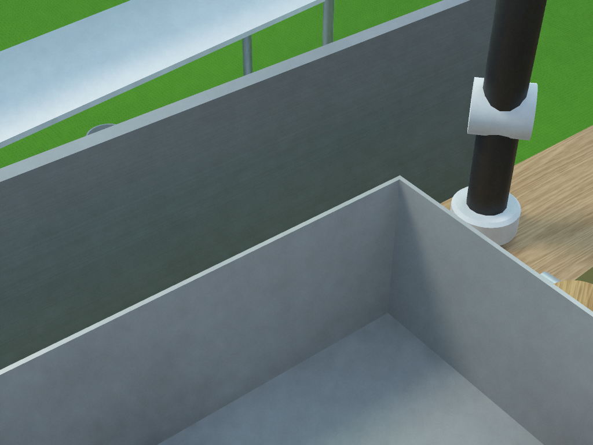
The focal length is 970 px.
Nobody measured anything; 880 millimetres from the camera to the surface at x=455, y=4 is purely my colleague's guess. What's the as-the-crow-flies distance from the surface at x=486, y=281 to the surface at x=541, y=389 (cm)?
They're about 10.2 cm apart.
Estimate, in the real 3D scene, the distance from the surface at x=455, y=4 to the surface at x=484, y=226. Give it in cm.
They're about 31.4 cm apart.
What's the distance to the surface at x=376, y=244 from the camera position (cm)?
The camera is 89.7 cm from the surface at x=376, y=244.
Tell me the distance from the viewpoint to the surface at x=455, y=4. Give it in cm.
119.3 cm from the camera.
